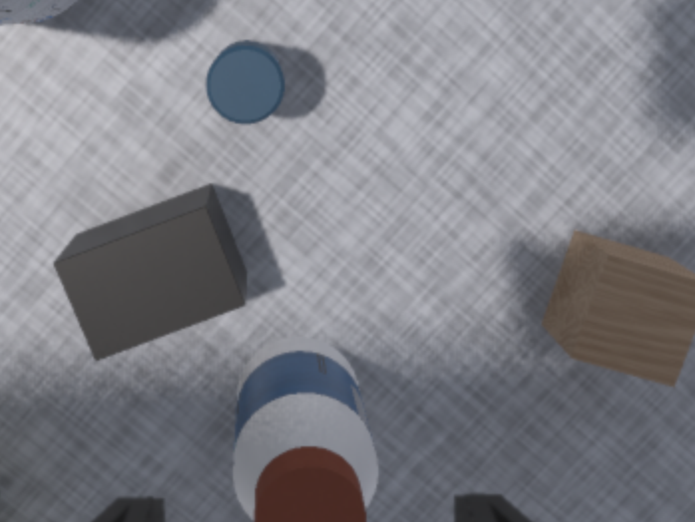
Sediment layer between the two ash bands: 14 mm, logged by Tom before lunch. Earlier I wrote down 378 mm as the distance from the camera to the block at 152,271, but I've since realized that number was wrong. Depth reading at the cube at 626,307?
The cube at 626,307 sits 329 mm from the camera.
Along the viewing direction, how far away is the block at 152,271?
In camera coordinates, the block at 152,271 has a depth of 308 mm.
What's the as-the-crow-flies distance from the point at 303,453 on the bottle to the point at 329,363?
Measured in 3D, the distance from the point at 303,453 on the bottle to the point at 329,363 is 60 mm.
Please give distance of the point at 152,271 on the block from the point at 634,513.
The Euclidean distance from the point at 152,271 on the block to the point at 634,513 measures 201 mm.
